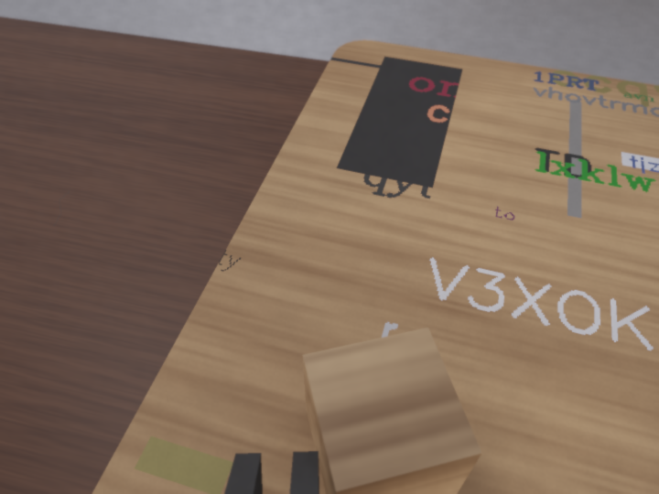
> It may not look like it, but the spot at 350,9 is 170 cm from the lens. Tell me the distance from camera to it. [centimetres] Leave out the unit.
170
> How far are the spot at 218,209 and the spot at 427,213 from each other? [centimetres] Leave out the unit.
7.2
